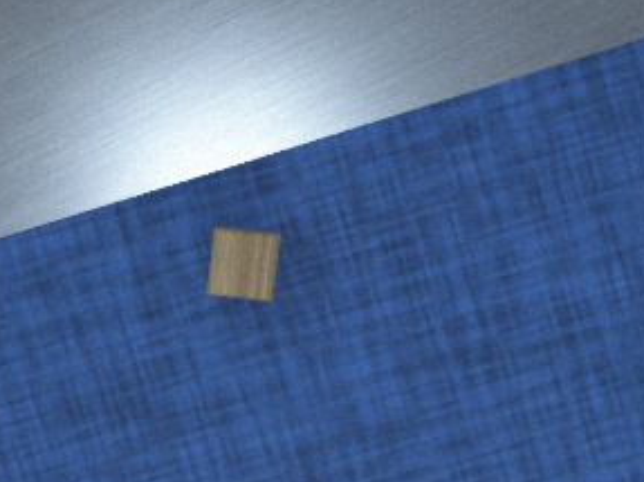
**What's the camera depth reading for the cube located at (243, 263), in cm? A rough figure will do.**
Looks like 41cm.

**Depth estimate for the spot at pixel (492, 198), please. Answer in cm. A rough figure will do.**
I'd estimate 45cm.

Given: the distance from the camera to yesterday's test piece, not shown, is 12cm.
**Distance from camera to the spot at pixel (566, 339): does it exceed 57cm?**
Nope

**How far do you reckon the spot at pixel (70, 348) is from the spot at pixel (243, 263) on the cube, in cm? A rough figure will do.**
It comes to 10cm.

